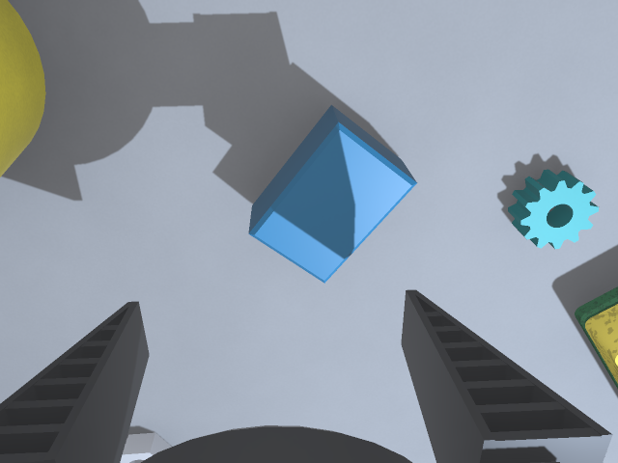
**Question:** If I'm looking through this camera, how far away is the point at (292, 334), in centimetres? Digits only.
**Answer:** 18.7

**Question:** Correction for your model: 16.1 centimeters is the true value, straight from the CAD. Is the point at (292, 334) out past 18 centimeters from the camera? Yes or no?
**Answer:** no

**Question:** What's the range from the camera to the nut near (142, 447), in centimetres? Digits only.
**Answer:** 17.2

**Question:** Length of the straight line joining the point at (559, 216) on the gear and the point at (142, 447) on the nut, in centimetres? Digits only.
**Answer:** 15.3

